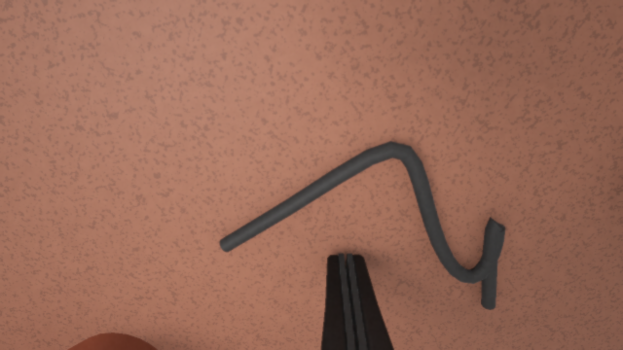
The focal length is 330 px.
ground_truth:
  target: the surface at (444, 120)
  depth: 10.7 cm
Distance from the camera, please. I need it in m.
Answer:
0.107m.
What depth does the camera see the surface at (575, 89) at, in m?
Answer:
0.103m.
